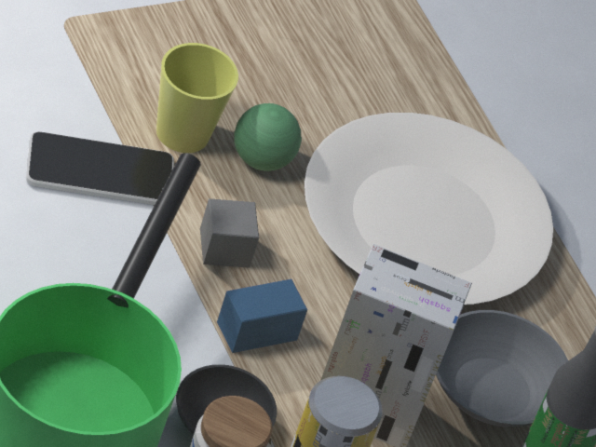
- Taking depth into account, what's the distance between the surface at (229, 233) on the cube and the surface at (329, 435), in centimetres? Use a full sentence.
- The segment joining the surface at (229, 233) on the cube and the surface at (329, 435) has a length of 30 cm.
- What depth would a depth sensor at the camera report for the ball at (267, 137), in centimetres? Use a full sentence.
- The ball at (267, 137) has a depth from the camera of 279 cm.
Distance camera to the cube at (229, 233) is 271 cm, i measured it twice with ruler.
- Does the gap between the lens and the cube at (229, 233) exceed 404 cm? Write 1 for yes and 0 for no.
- 0
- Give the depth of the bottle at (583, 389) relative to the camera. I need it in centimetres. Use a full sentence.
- Along the camera's viewing axis, the bottle at (583, 389) is 252 cm out.
